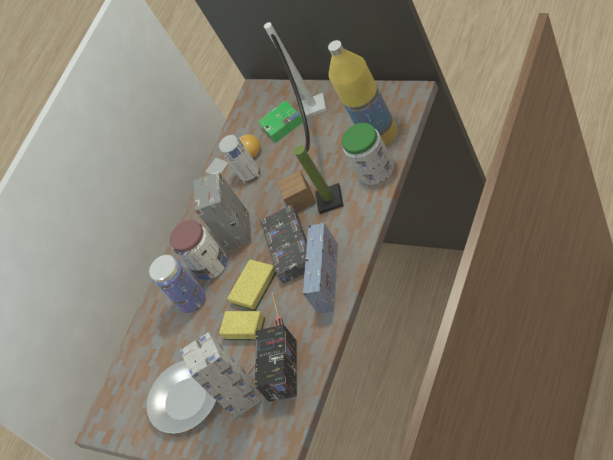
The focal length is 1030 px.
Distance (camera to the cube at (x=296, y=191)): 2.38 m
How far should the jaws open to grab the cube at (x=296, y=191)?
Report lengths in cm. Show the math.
Depth ≈ 238.0 cm, as given
Edges: (283, 198), (309, 185)
Size in pixels = √((309 - 283)² + (198 - 185)²) = 29 px
True size = depth · size in pixels / focal length = 238.0 · 29 / 1030 = 6.7 cm
